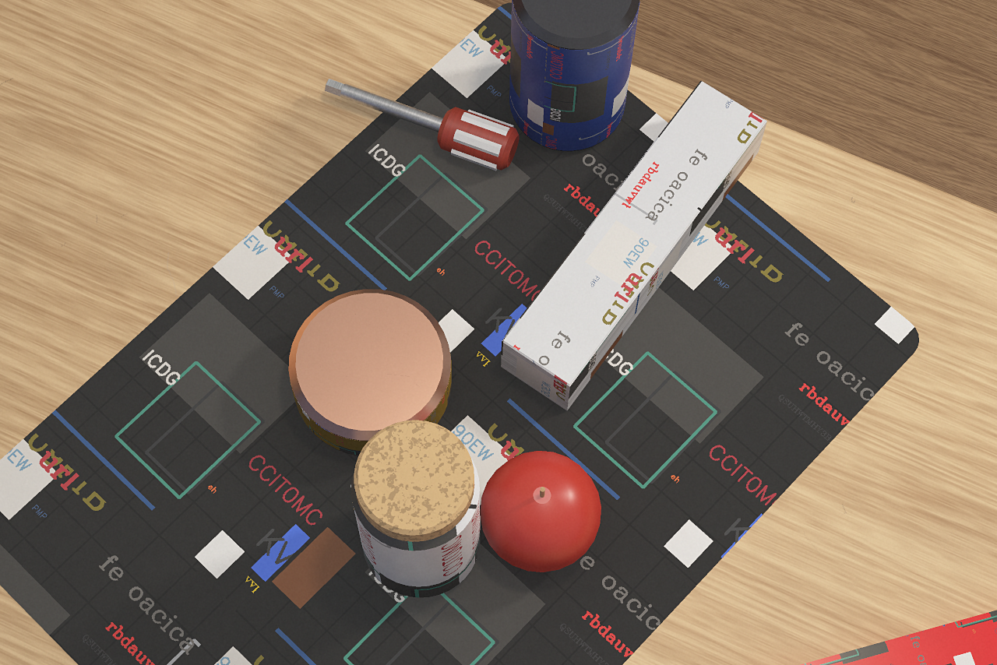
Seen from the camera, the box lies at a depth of 103.1 cm.
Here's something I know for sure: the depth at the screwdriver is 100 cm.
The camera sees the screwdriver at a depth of 100 cm.
